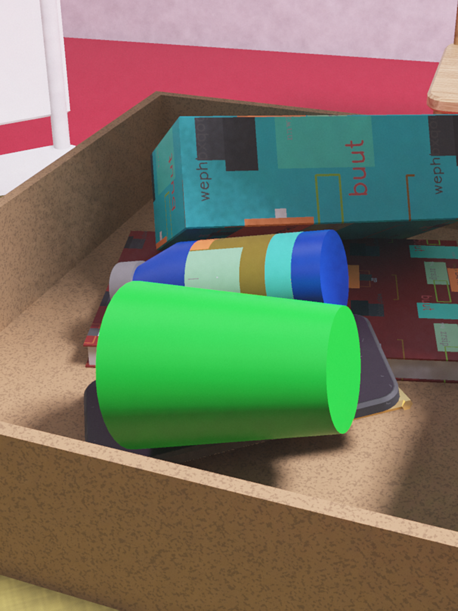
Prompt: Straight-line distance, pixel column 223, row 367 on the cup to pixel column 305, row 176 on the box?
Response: about 19.4 cm

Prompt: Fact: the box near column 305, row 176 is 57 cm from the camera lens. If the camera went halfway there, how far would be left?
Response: 28.5 cm

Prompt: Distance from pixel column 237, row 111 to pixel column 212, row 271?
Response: about 24 cm

